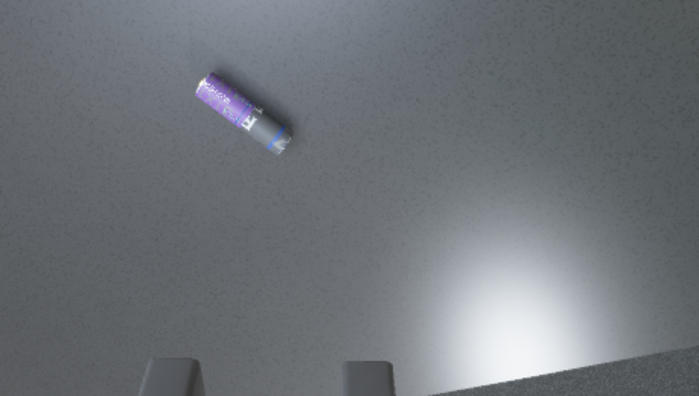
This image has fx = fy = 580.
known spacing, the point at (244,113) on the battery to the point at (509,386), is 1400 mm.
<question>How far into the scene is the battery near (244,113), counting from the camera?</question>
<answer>The depth is 279 mm.</answer>
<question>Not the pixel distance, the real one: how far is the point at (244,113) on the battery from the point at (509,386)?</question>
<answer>No need to estimate: it's 1400 mm.</answer>
